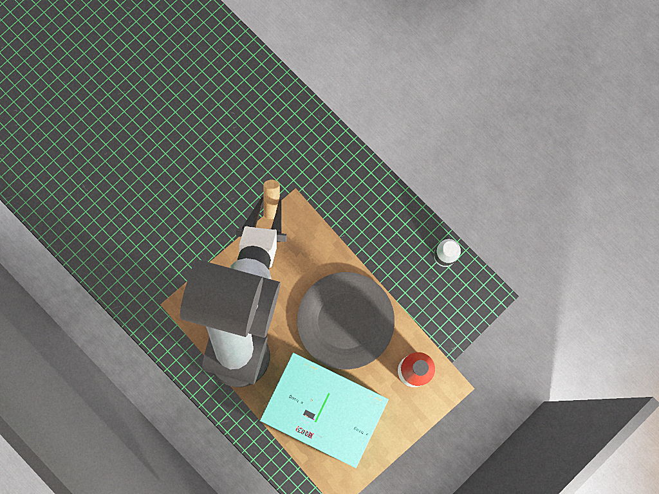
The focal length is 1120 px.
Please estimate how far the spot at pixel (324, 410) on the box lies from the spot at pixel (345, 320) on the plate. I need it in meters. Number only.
0.2
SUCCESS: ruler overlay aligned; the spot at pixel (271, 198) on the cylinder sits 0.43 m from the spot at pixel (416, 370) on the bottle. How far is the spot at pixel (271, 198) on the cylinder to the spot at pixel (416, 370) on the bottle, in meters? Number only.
0.43
